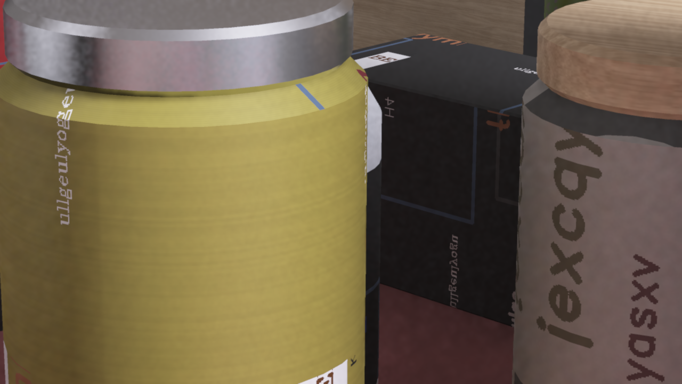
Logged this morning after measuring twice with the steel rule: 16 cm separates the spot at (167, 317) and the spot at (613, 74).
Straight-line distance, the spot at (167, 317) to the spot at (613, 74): 16 cm.
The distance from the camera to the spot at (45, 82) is 57.7 cm.
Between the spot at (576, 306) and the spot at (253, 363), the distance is 11.5 cm.
